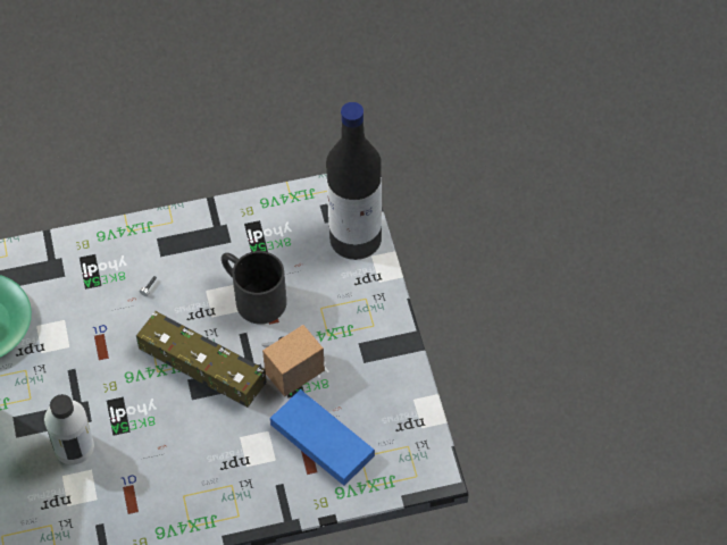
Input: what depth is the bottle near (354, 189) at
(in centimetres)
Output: 256 cm
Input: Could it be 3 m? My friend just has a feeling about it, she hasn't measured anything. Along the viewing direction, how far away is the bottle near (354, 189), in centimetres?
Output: 256 cm
